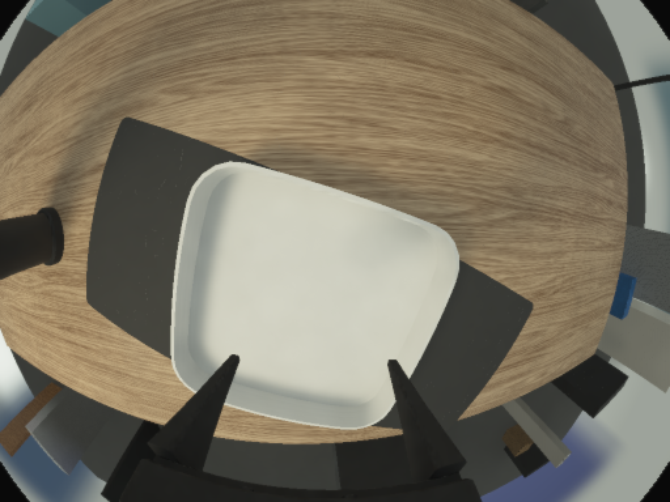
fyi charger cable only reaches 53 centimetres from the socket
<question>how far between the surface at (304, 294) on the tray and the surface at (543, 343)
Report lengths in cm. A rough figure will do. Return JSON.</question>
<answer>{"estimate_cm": 43}</answer>
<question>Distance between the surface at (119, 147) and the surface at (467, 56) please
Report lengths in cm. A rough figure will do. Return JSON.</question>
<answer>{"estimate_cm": 44}</answer>
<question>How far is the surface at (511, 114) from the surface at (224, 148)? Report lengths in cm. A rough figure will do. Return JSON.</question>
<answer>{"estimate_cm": 35}</answer>
